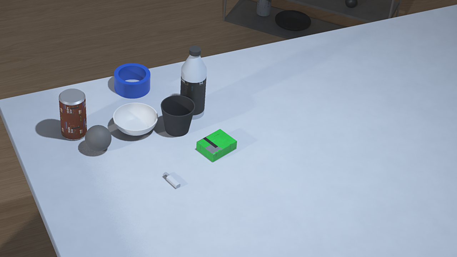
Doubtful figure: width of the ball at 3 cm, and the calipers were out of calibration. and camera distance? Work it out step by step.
Real span: about 6.5 cm
Opposite edges: (87, 130), (109, 145)
Apparent span = sqrt((109 - 87)^2 + (145 - 130)^2) = 27 px
Focal length: about 880 px
Depth = focal length * real span / apparent span = 880 * 6.5 / 27 = 211.9 cm
